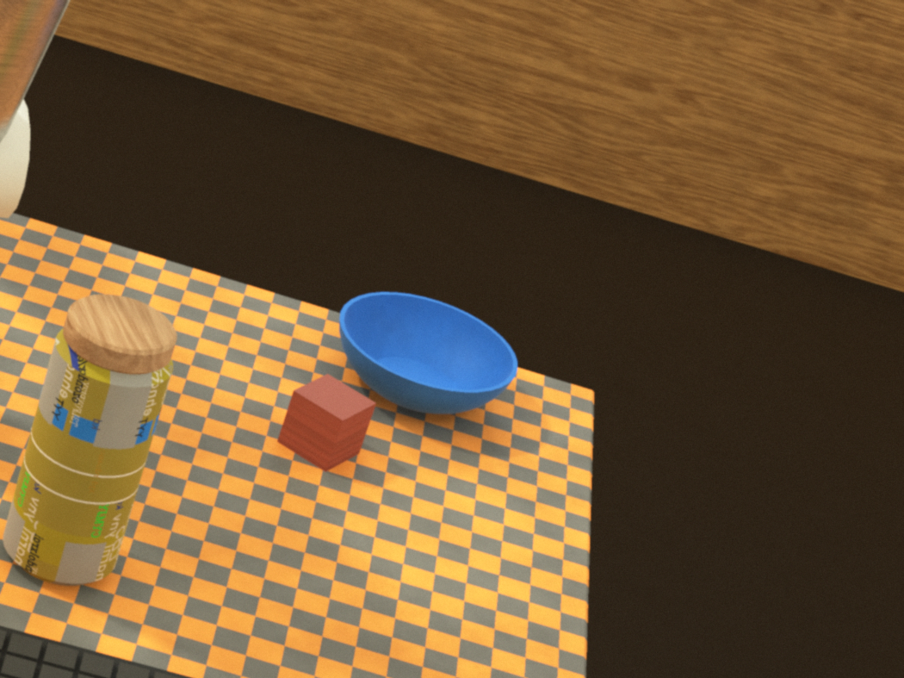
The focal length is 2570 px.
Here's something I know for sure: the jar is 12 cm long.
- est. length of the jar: 12 cm.
